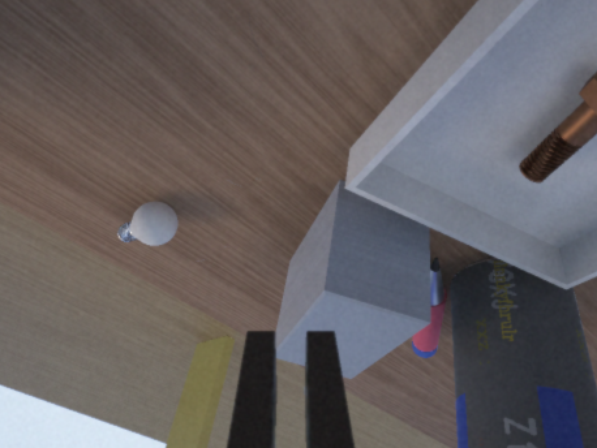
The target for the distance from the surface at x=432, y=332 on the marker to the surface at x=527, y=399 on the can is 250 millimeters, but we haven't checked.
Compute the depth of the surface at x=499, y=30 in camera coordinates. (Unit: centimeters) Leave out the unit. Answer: 13.6
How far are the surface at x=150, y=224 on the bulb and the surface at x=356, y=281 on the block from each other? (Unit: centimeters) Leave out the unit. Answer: 12.3
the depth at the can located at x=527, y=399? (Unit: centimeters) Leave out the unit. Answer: 21.3
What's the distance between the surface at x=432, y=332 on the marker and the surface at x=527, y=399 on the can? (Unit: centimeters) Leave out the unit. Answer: 10.2
